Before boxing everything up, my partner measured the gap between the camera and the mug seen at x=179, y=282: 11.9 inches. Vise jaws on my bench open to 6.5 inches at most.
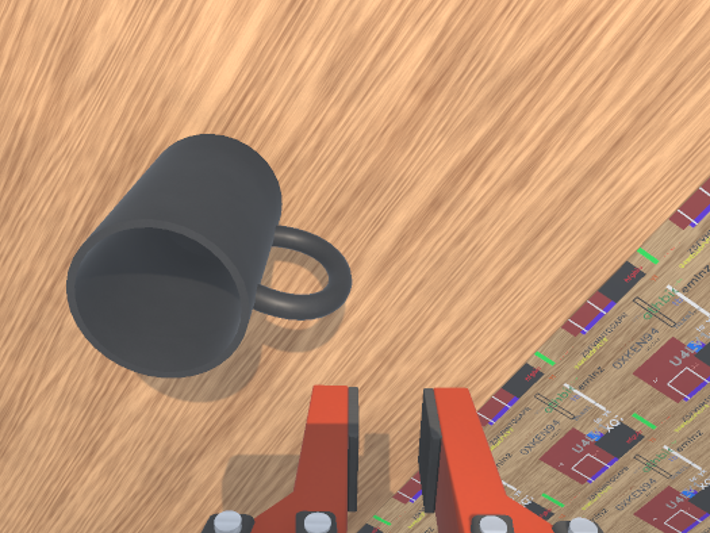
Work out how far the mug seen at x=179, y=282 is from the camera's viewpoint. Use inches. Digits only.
11.9

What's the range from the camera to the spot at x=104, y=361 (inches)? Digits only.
14.3

